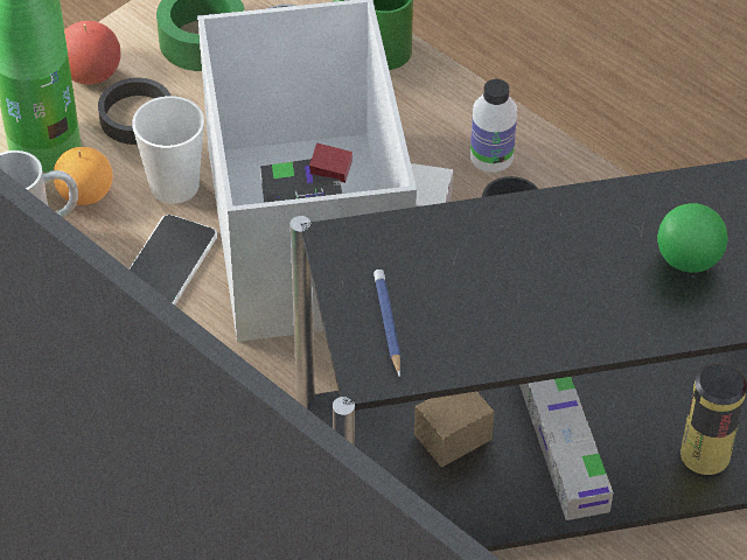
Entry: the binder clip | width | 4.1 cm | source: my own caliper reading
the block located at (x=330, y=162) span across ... 4 cm.
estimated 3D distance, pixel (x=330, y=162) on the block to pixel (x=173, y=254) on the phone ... 25 cm.
